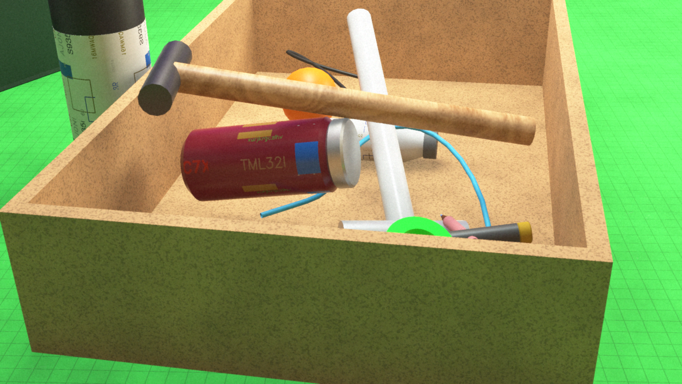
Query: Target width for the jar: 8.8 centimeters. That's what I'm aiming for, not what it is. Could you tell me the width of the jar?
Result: 6.4 centimeters
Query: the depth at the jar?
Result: 71 centimeters
